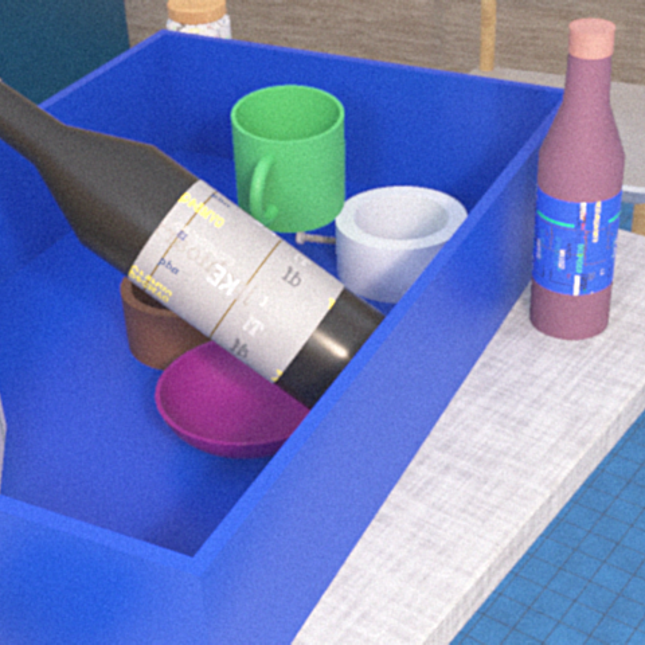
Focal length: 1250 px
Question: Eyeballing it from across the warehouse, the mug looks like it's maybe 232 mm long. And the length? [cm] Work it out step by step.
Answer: Depth ≈ 98.2 cm
Edges: (286, 86), (289, 231)
Apparent size = √((289 − 286)² + (231 − 86)²) = 145 px
True size = depth × apparent size ÷ focal length = 98.2 × 145 ÷ 1250 = 11.4 cm
